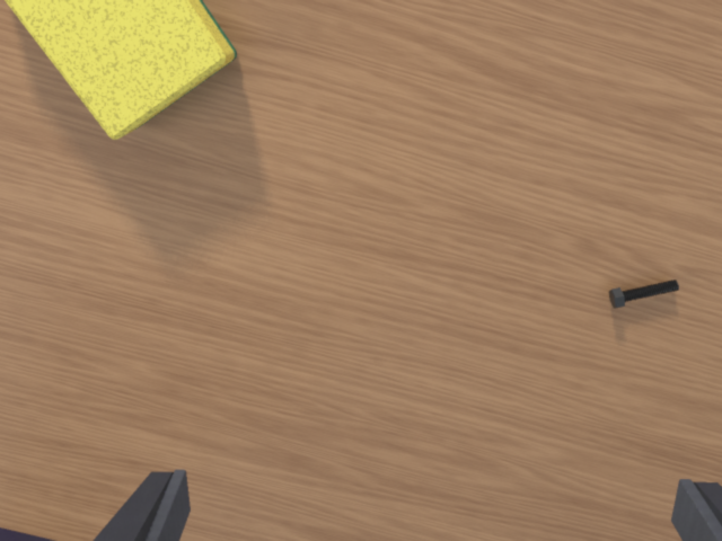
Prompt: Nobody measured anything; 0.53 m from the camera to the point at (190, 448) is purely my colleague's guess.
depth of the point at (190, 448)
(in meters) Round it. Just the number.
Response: 0.38

